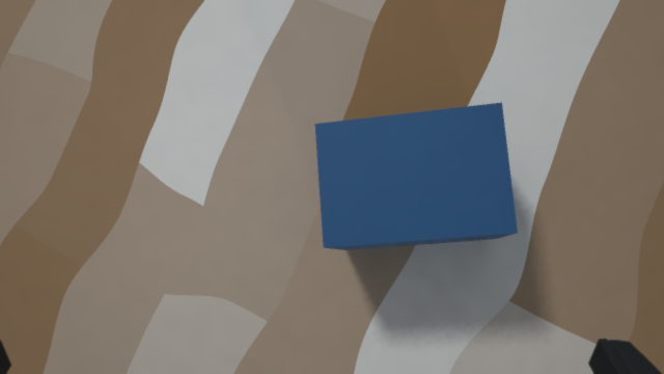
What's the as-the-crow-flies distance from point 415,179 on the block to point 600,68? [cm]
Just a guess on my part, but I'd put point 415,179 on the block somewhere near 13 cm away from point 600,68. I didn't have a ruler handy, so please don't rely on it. It comes to 10.6 cm.
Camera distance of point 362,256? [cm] Roughly 22.9 cm from the viewpoint.
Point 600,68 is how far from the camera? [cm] Roughly 22.2 cm from the viewpoint.
